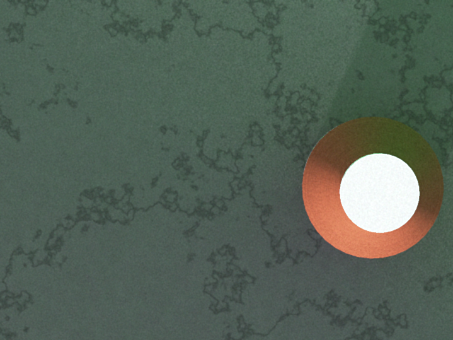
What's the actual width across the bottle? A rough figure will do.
6 cm
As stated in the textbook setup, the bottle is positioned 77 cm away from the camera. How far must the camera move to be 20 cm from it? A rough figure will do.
57 cm
